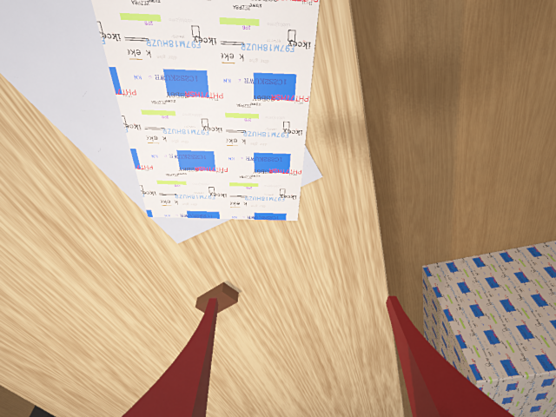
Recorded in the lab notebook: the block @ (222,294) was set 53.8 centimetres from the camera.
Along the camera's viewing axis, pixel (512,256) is 144.6 centimetres out.
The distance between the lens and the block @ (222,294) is 53.8 centimetres.
